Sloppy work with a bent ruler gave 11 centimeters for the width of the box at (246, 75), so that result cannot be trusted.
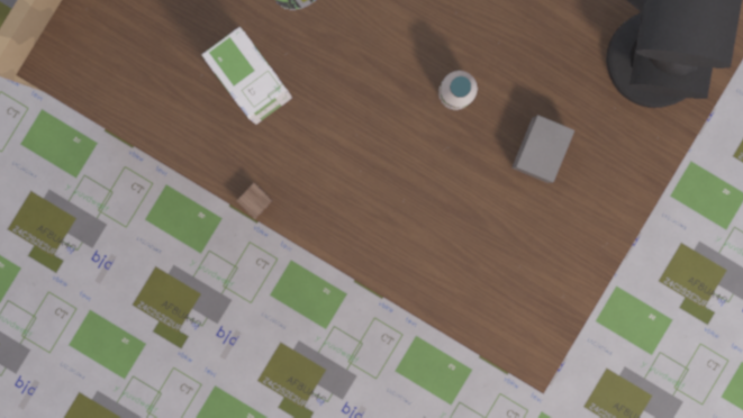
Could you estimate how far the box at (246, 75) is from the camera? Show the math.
Physical size ≈ 6.3 cm
Edges: (228, 89), (265, 62)
Size in the image = √((265 - 228)² + (89 - 62)²) = 46 px
Focal length ≈ 1560 px
Depth = focal length · physical size / size in the image = 1560 · 6.3 / 46 = 213.7 cm
